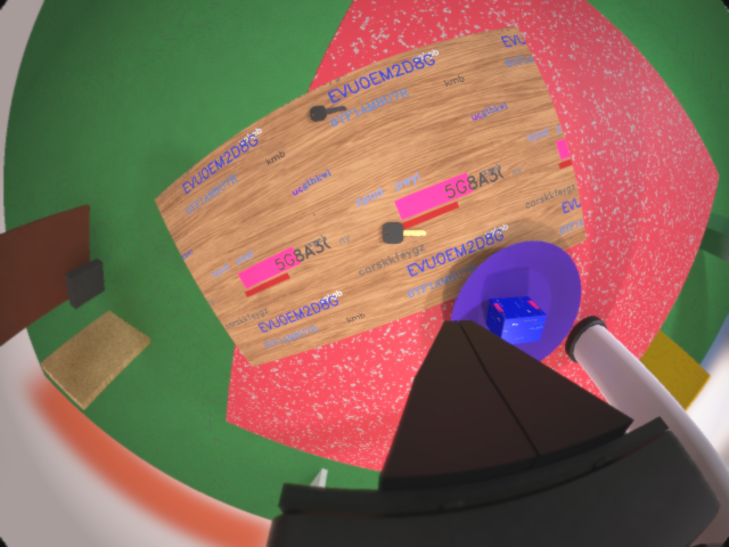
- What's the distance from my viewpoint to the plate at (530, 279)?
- I'd say 35 centimetres.
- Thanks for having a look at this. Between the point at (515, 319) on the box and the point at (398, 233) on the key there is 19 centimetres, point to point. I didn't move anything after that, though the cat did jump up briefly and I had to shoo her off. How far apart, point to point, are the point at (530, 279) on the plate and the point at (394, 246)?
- I get 21 centimetres.
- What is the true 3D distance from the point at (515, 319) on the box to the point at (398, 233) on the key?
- It comes to 19 centimetres.
